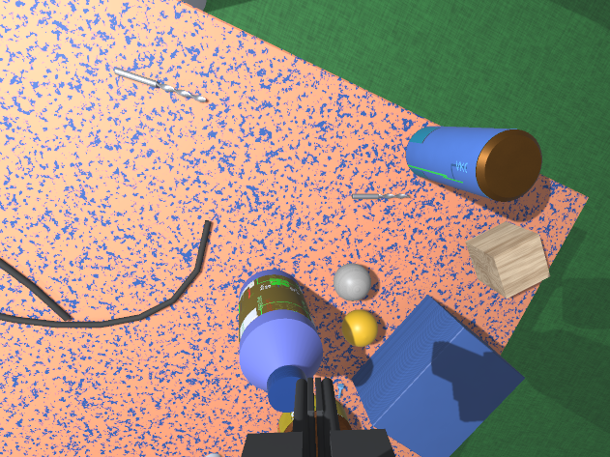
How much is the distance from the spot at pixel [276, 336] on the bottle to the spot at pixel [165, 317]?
16.5 centimetres.
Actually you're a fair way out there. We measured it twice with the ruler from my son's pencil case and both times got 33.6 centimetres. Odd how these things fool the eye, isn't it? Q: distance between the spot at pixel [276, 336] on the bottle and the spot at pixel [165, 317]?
33.6 centimetres.
